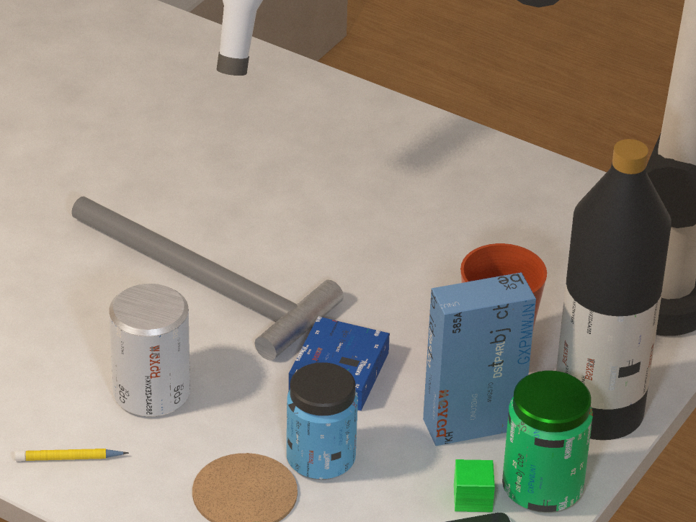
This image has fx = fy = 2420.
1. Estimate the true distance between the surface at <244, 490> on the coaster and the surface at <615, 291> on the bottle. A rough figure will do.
Approx. 0.4m.
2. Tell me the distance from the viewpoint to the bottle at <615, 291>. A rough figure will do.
Approx. 2.2m.
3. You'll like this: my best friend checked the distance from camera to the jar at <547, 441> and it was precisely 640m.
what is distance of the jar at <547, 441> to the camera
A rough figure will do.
Roughly 2.1m. The 640m figure must have the wrong number or unit.
